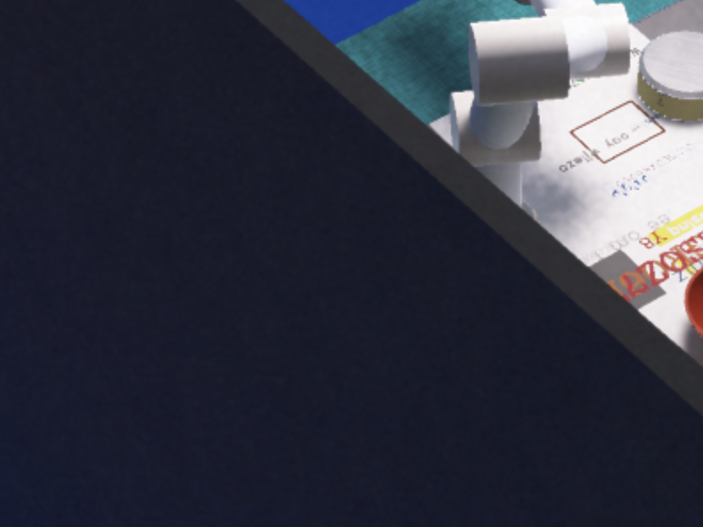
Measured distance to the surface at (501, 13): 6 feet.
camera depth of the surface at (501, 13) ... 6 feet
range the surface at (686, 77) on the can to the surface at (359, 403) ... 2 feet
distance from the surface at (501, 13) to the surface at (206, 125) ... 2 feet
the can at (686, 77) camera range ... 6 feet
